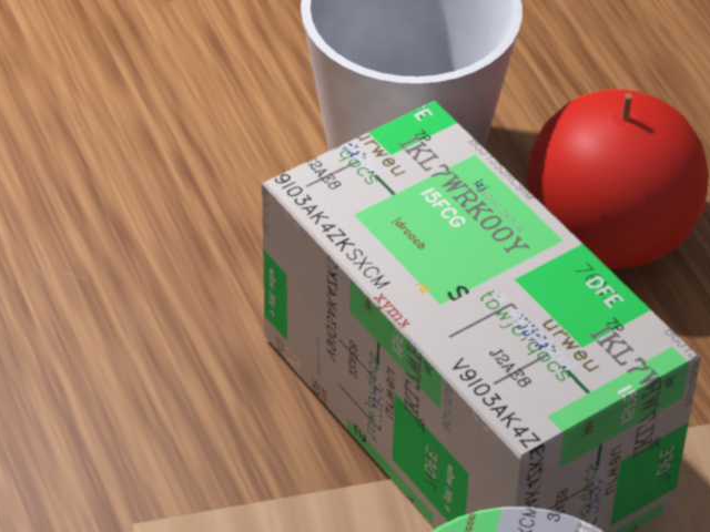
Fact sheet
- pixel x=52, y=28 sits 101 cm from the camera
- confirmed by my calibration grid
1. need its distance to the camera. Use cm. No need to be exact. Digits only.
101
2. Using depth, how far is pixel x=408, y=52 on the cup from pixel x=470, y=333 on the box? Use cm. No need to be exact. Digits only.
20
